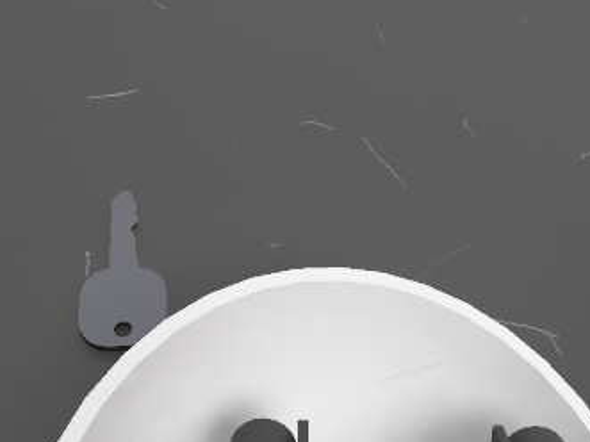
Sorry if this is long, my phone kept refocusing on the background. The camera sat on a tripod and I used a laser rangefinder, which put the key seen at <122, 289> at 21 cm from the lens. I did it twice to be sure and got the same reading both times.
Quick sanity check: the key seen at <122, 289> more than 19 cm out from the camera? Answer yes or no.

Yes

